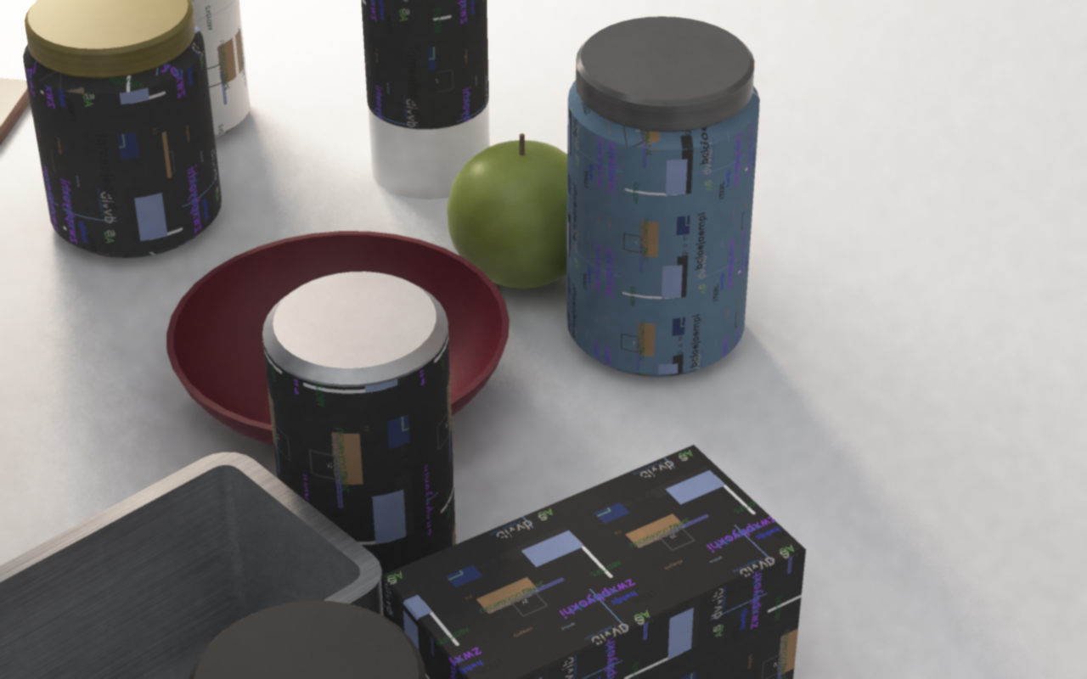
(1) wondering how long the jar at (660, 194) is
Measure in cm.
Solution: Approx. 15.4 cm.
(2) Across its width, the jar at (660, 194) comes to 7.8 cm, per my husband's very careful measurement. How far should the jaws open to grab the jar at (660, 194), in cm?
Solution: 7.8 cm.
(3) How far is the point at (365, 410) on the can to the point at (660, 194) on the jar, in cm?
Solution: Approx. 18.6 cm.
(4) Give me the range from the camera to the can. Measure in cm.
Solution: Approx. 73.2 cm.
